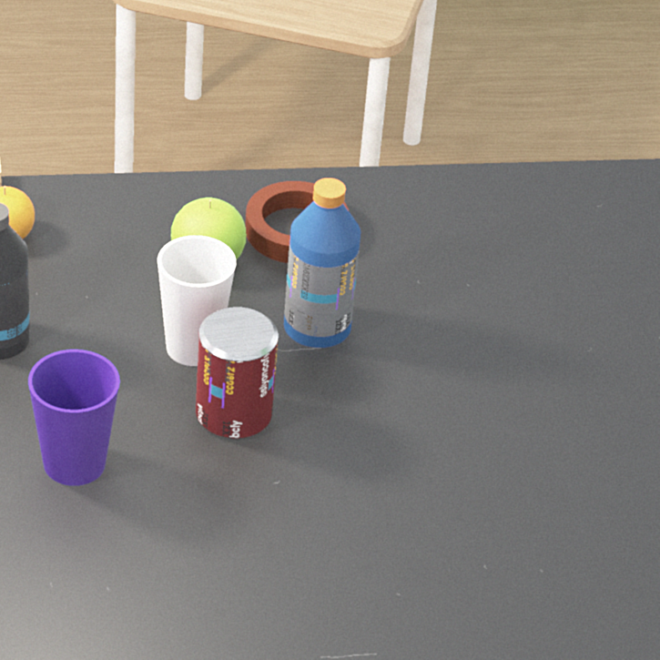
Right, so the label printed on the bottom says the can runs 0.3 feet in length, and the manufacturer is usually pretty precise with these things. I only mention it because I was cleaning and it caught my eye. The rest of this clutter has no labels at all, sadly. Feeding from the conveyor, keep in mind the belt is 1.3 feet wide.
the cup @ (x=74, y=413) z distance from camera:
5 feet
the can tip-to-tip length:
0.3 feet
